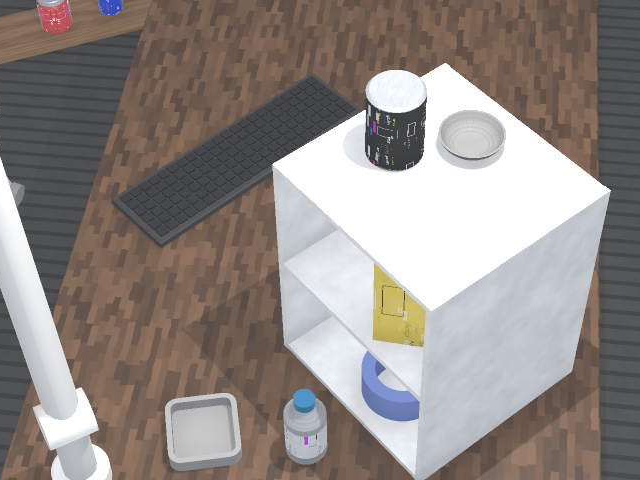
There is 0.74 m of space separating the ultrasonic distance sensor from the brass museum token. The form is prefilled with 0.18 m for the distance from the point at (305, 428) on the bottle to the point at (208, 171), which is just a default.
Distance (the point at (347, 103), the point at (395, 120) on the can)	0.69 m
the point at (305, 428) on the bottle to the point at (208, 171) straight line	0.57 m
